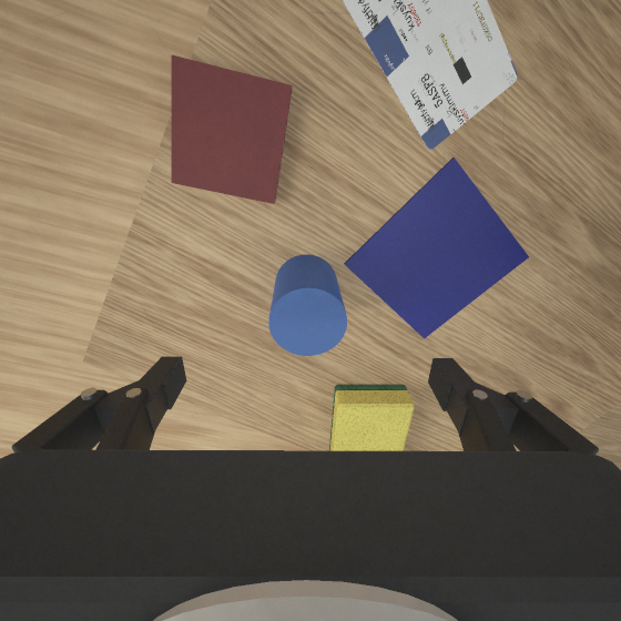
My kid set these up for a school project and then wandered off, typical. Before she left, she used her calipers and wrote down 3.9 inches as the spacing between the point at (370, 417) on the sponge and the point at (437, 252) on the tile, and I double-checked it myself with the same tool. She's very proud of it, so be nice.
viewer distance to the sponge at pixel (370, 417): 7.3 inches.
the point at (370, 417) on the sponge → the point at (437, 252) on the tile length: 3.9 inches.
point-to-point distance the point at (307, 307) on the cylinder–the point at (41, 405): 7.5 inches.
